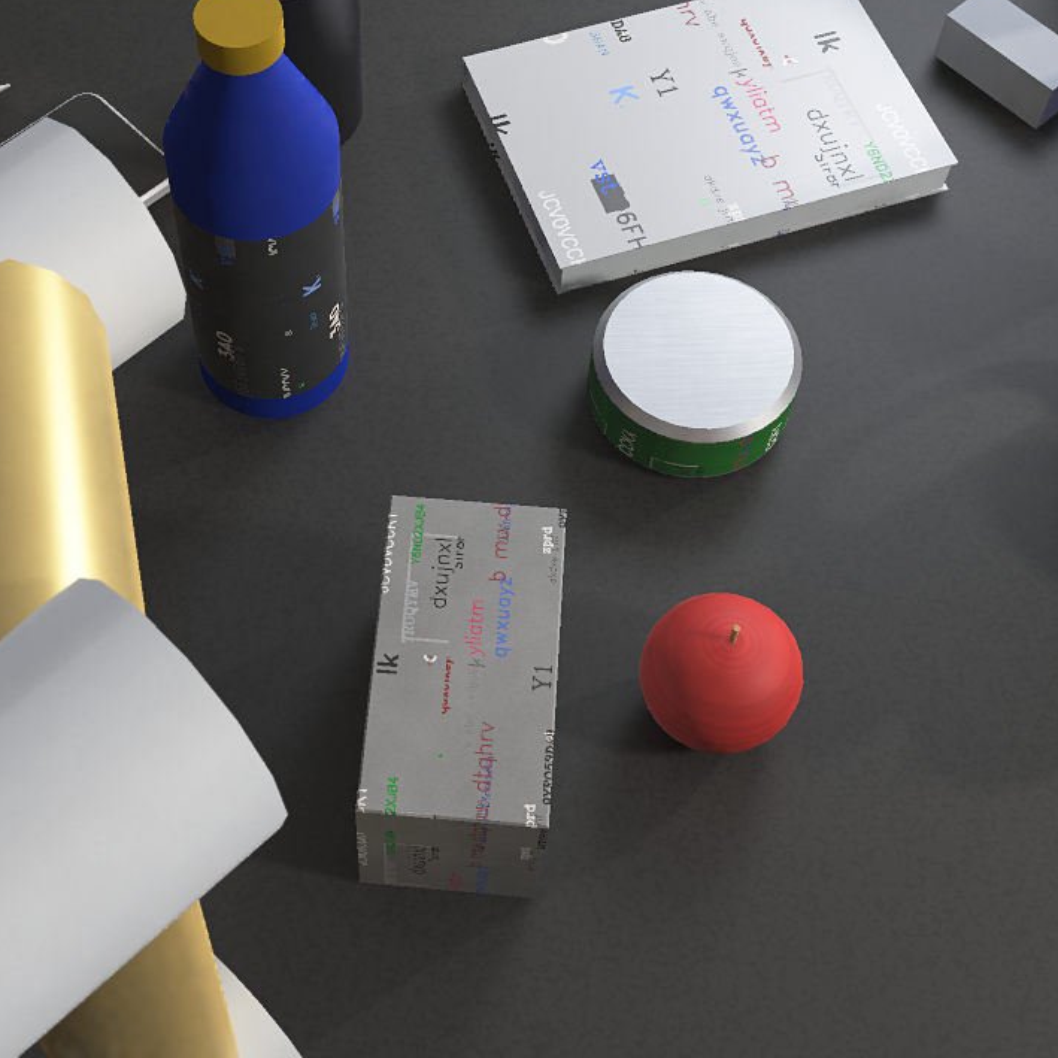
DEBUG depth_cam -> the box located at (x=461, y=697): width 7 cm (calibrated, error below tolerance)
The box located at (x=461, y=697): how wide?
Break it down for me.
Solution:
Real size = 7.0 cm (from the question)
No estimate is needed, so the answer is 7.0 cm.
